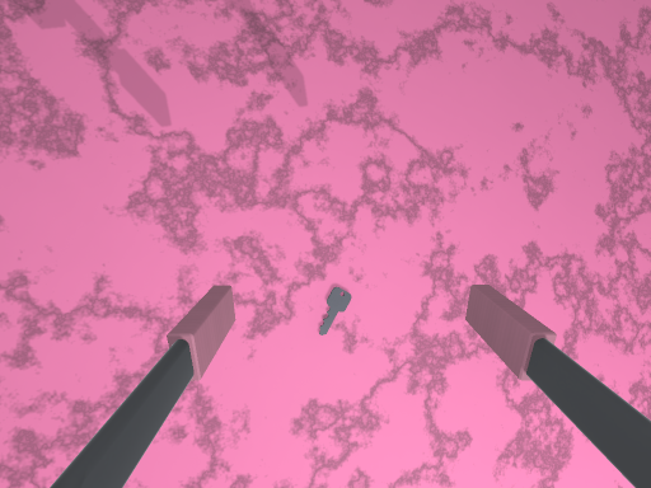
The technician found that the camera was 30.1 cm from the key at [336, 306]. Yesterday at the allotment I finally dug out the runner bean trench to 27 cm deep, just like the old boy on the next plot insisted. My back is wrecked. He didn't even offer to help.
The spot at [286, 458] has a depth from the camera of 28.6 cm.
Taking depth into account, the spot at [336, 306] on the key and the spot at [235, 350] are 12 cm apart.
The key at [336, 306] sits 30.1 cm from the camera.
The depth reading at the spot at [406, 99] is 33.7 cm.
